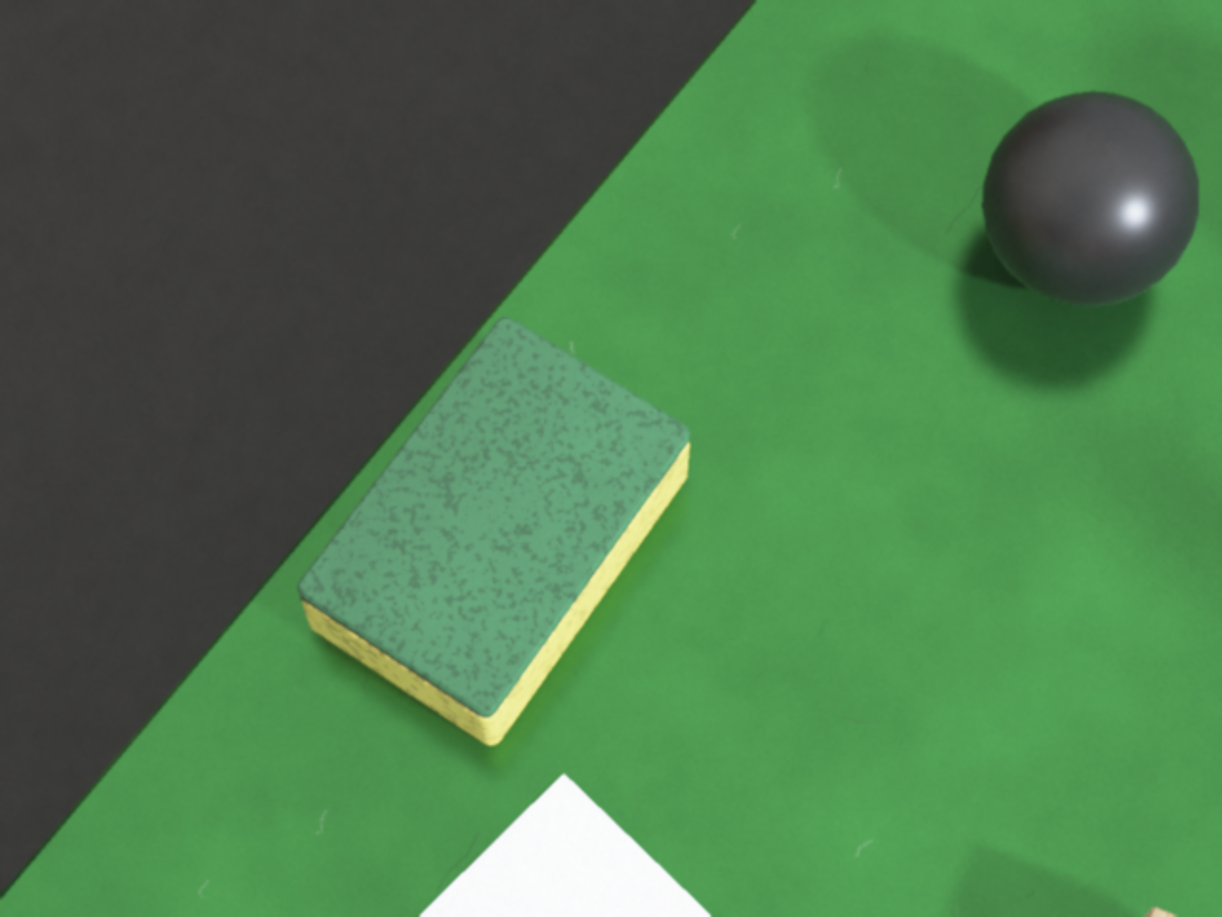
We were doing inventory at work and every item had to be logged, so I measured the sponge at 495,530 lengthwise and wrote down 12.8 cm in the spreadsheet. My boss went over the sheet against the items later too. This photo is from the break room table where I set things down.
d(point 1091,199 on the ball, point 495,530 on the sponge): 23.5 cm.
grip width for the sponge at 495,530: 8.6 cm.
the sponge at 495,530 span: 12.8 cm.
